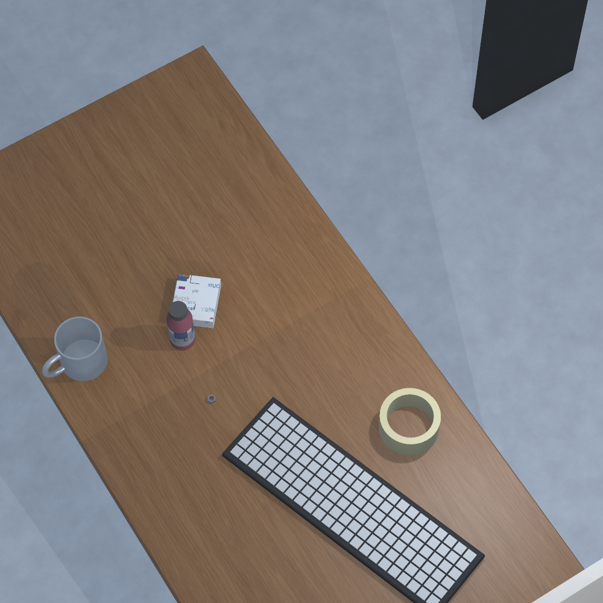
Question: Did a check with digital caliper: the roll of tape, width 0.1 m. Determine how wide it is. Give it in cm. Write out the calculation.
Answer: Actual size ≈ 10.0 cm (as stated)
Answer: 10.0 cm
